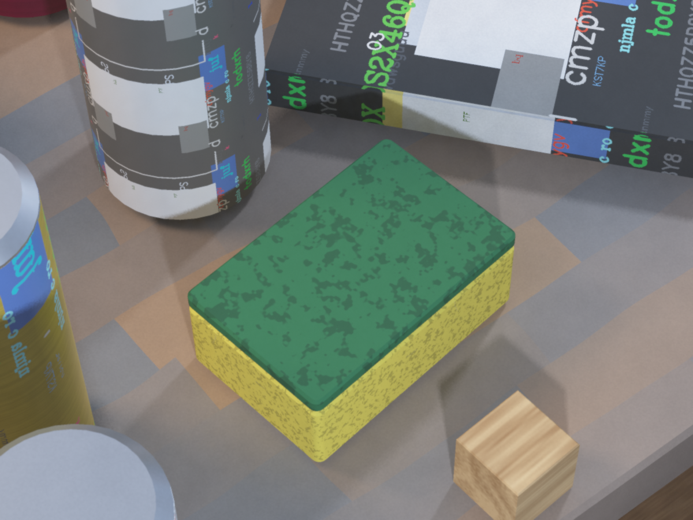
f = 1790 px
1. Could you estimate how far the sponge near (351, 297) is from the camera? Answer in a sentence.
The range from the camera to the sponge near (351, 297) is 23 inches.
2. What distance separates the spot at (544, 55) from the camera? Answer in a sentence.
The distance between the lens and the spot at (544, 55) is 26.5 inches.
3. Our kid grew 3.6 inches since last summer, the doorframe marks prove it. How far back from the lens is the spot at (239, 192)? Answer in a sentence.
The z-distance from the camera to the spot at (239, 192) is 25.5 inches.
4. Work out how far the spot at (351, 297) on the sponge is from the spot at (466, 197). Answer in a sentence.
Between the spot at (351, 297) on the sponge and the spot at (466, 197), the distance is 2.2 inches.
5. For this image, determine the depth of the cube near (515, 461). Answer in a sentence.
Relative to the camera, the cube near (515, 461) sits at a depth of 22 inches.
